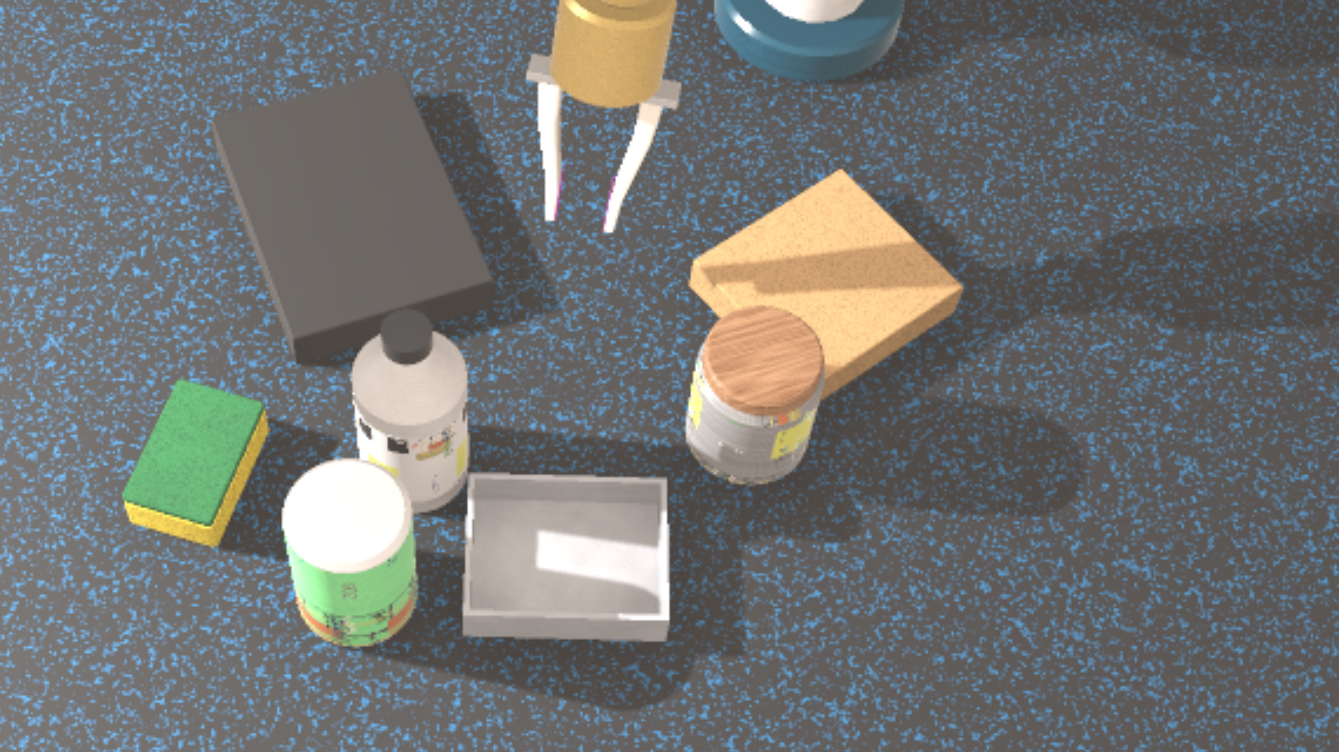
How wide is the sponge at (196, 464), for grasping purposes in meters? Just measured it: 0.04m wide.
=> 0.04m
